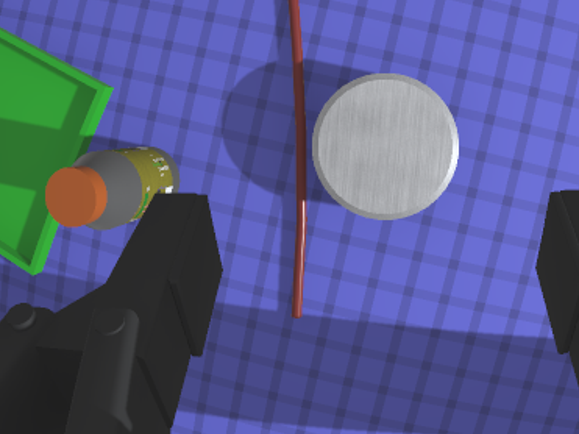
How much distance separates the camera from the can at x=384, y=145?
The can at x=384, y=145 sits about 358 millimetres away.
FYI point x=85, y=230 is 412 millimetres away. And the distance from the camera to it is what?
I'll go with the given 412 millimetres.
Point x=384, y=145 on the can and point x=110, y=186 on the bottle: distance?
Straight line: 146 millimetres.
